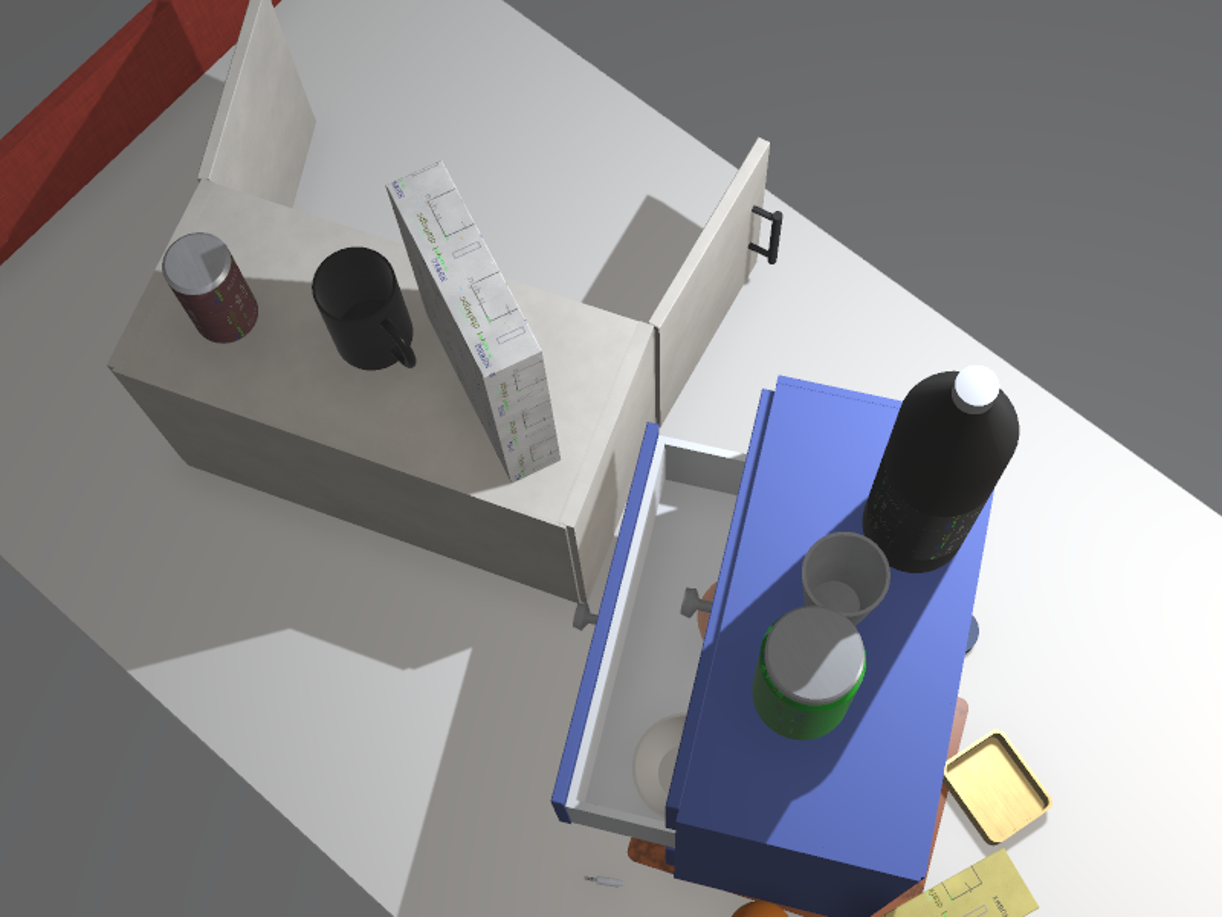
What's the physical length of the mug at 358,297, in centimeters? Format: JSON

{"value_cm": 12.5}

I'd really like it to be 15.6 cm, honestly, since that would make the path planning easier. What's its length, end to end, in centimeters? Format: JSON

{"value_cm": 12.5}

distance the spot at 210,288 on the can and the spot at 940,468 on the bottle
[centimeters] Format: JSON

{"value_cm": 74.4}

